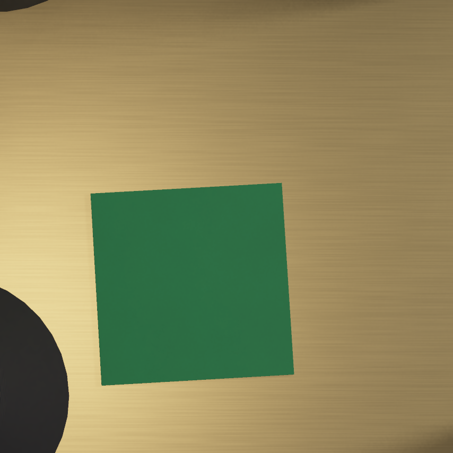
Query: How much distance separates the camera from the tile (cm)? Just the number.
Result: 69
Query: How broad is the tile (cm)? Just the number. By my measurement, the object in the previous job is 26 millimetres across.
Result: 5.9
